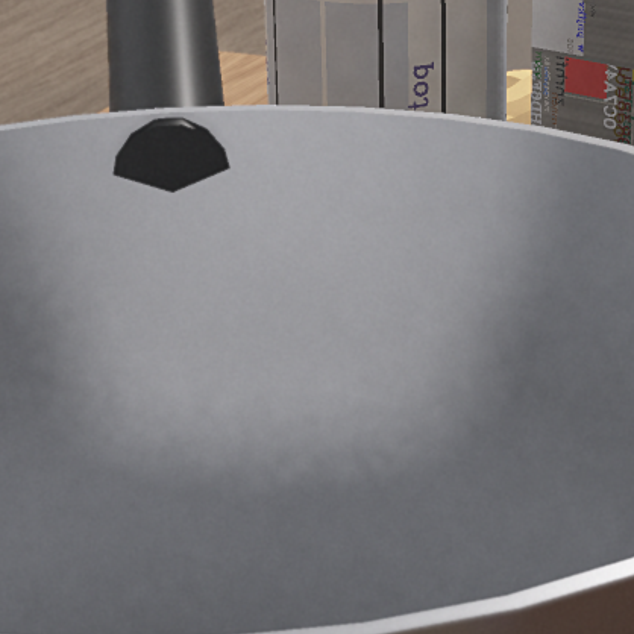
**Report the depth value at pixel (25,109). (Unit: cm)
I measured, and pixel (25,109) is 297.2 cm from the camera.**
297.2 cm

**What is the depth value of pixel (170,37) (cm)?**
approximately 47.7 cm

